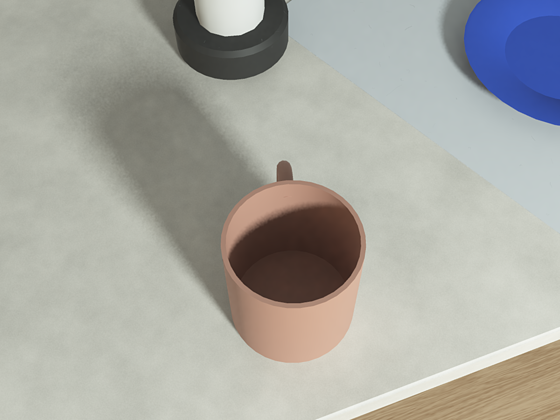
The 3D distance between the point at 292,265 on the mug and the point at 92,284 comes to 15cm.
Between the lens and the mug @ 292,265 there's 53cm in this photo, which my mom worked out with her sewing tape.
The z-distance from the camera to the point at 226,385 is 49cm.
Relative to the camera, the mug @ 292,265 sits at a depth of 53cm.
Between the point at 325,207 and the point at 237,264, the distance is 8cm.
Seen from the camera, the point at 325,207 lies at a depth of 47cm.
